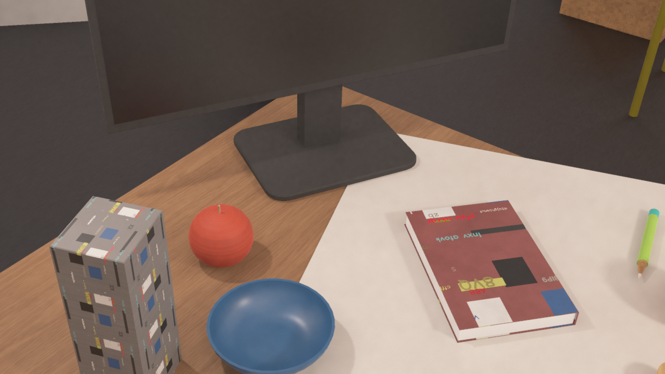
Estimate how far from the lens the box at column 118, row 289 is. Maybe 673 mm.
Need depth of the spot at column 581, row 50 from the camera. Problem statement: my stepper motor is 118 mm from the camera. I'd say 3052 mm.
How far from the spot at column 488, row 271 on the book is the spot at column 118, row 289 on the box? Estimated: 426 mm.
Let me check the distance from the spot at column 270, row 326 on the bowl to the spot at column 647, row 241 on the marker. 467 mm or so.
